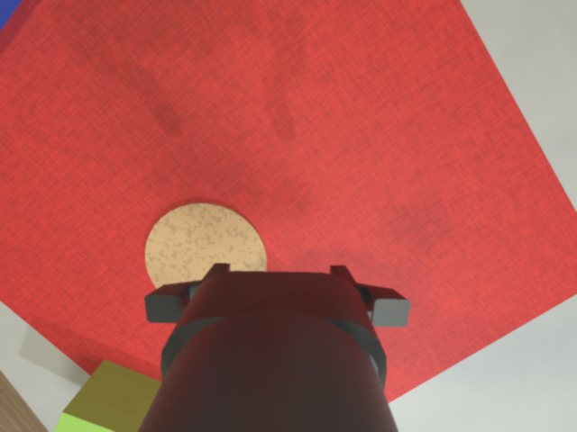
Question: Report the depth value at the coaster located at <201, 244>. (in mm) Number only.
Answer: 240

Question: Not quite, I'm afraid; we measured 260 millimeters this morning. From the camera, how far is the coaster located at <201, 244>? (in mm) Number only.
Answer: 260

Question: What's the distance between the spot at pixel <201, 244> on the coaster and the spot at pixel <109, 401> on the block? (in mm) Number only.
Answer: 167

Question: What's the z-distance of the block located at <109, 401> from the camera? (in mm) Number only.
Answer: 266

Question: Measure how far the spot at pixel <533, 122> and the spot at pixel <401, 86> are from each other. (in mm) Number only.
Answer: 113

